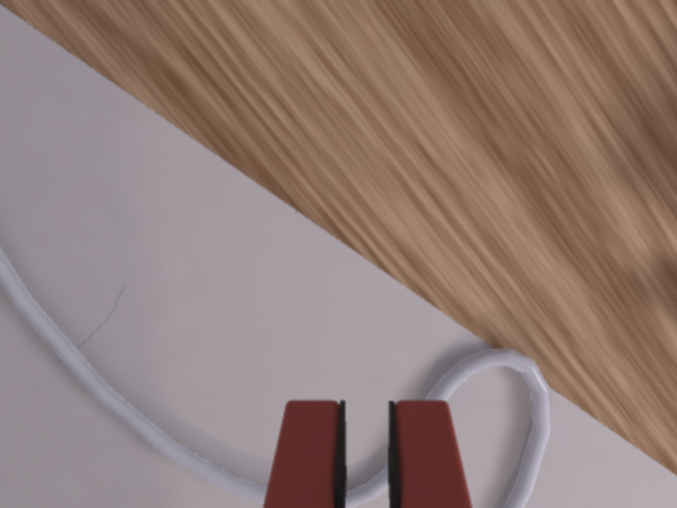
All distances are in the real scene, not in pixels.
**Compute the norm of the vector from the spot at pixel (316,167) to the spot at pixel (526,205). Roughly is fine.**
0.06 m

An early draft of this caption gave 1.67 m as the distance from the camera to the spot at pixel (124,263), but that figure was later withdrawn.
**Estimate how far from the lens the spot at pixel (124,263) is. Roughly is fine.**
0.2 m

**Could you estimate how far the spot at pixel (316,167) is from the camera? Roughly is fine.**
0.18 m

